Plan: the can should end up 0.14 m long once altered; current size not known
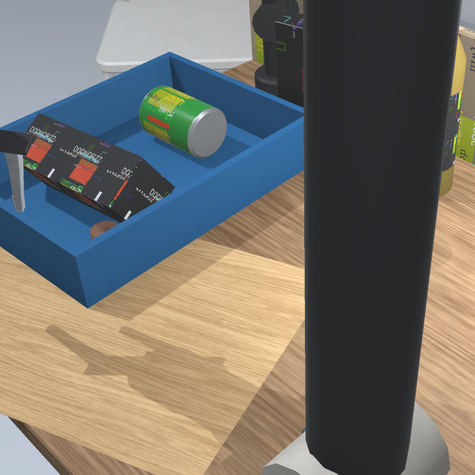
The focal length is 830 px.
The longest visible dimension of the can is 0.126 m.
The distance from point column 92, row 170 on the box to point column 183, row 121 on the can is 0.186 m.
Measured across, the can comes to 0.071 m.
